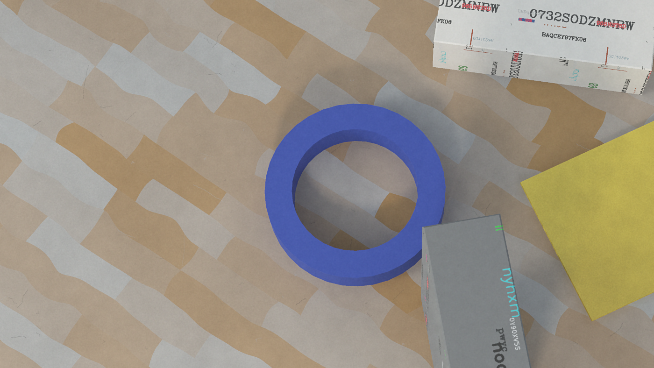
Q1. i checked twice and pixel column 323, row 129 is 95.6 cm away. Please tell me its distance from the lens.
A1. 95.6 cm.

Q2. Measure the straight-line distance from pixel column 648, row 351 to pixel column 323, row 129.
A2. Approximately 23.5 cm.

